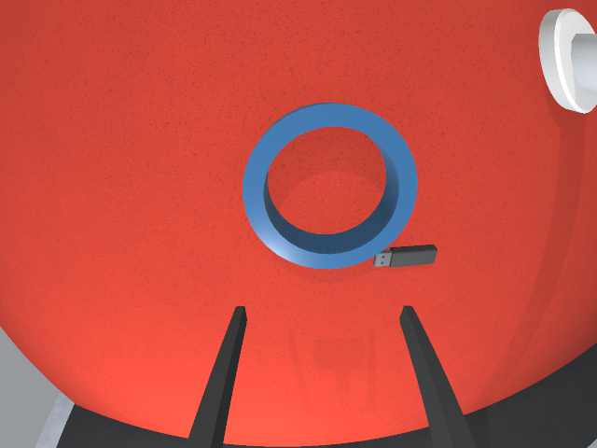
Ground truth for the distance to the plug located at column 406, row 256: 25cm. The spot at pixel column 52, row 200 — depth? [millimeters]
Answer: 225 millimetres
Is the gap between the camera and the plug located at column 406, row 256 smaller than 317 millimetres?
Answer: yep
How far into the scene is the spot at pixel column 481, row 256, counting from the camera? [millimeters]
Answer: 268 millimetres
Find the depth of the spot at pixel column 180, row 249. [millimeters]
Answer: 257 millimetres
